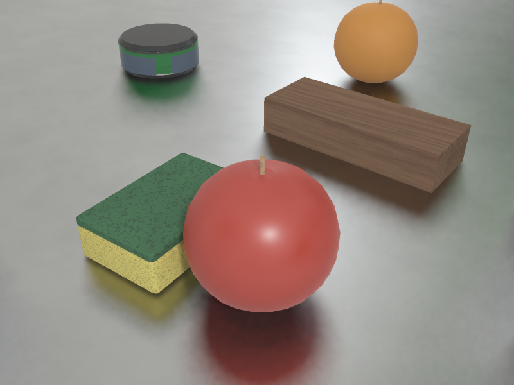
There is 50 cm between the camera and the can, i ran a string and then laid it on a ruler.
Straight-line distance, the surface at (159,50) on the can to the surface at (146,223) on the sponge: 26 cm.
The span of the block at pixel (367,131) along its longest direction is 15 cm.
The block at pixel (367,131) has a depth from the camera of 37 cm.
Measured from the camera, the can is 50 cm away.
